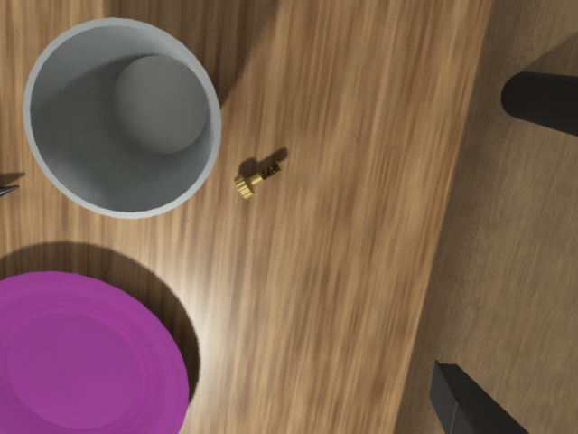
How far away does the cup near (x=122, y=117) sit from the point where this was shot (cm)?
30.2 centimetres.
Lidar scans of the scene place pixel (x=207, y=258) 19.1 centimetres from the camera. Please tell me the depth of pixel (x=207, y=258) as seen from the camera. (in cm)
19.1 centimetres.
